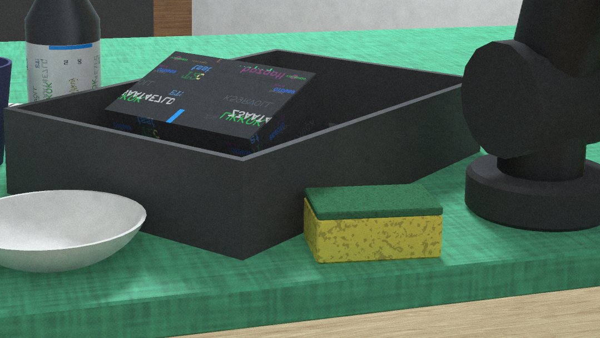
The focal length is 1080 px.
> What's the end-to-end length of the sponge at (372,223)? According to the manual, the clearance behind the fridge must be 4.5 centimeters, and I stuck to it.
10 centimeters
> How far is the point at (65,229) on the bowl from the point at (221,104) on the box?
17 centimeters
